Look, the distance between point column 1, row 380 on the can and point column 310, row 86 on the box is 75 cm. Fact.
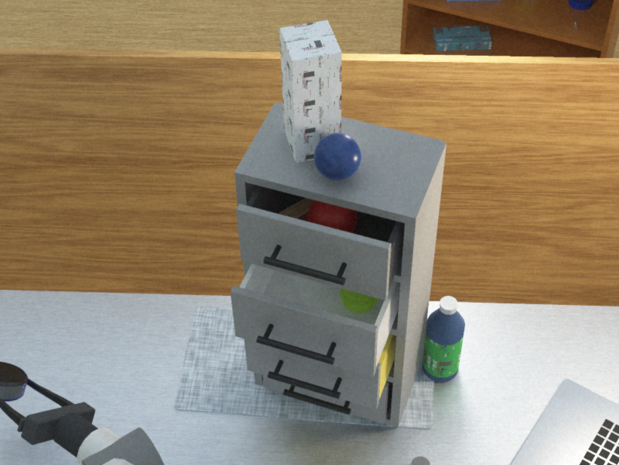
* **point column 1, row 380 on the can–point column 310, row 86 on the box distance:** 75 cm
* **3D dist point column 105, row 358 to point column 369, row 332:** 66 cm
